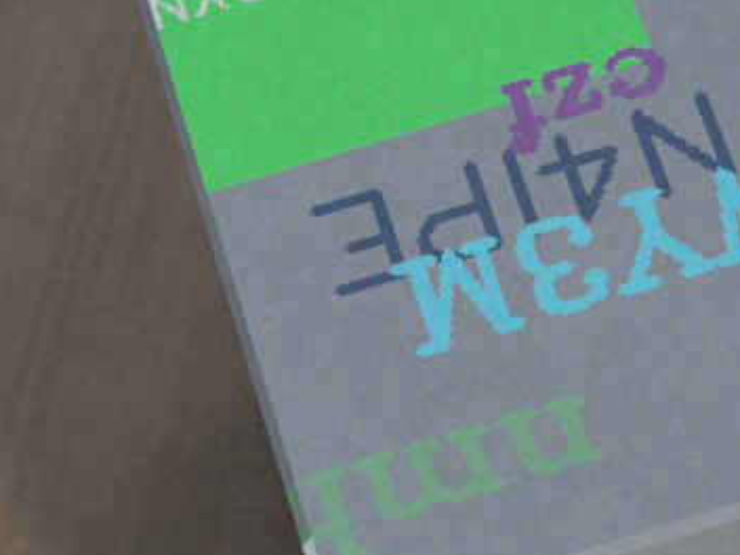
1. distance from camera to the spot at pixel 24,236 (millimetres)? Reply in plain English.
The spot at pixel 24,236 has a depth from the camera of 565 mm.
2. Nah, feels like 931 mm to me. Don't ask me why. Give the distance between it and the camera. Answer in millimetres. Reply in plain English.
Measured from the camera, the spot at pixel 24,236 is 565 mm away.
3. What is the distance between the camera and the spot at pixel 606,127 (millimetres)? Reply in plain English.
The spot at pixel 606,127 is at a depth of 282 mm.
